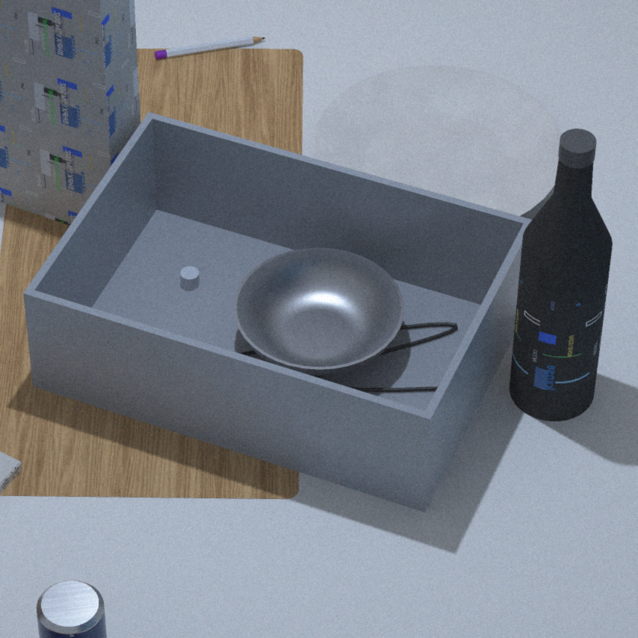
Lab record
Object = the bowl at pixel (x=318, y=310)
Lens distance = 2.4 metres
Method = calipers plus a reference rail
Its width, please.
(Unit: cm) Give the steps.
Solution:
Depth = 240.0 cm (from the question)
Opposite edges: (239, 285), (396, 334)
Apparent size = sqrt((396 - 239)^2 + (334 - 285)^2) = 164 px
Focal length ≈ 2650 px
Physical size = depth * apparent size / focal length = 240.0 * 164 / 2650 = 14.9 cm
